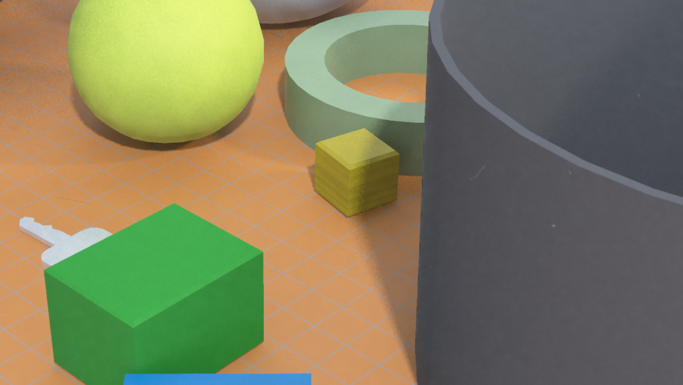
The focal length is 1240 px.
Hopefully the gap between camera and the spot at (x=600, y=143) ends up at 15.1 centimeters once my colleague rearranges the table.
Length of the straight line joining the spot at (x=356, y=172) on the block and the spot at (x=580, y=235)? 18.2 centimeters
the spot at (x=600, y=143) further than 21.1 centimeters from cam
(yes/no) yes
